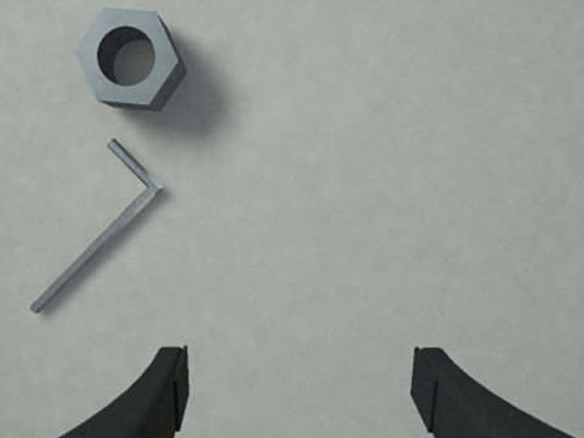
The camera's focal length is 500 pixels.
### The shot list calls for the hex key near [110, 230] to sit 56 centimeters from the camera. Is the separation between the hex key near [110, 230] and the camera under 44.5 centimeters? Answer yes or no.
Yes

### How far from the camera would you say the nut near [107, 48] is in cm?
21.4 centimeters

